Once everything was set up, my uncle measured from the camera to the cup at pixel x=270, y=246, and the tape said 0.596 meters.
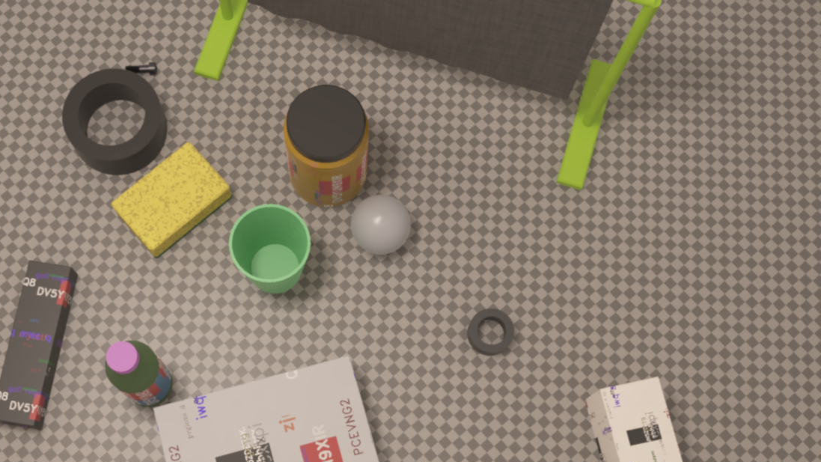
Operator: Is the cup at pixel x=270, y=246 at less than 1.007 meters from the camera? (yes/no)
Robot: Yes
